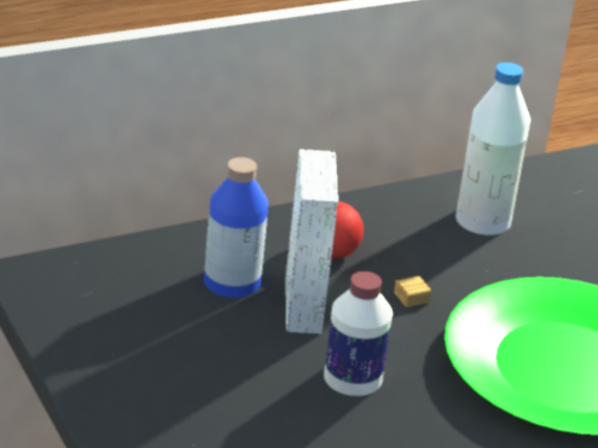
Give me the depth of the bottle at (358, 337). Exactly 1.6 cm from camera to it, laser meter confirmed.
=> Roughly 1.6 meters. The 1.6 cm figure must have the wrong number or unit.
